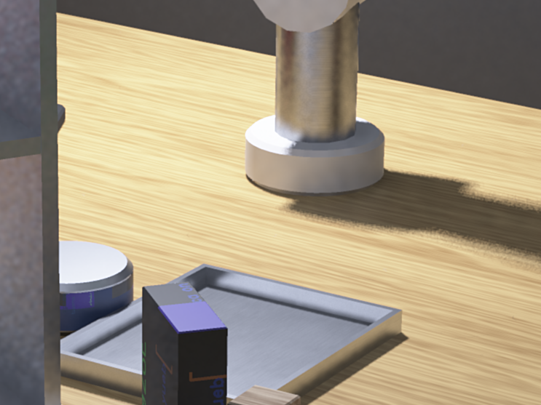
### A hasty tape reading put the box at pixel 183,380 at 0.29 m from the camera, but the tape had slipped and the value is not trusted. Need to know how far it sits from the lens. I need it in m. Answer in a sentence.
It's 1.34 m away.

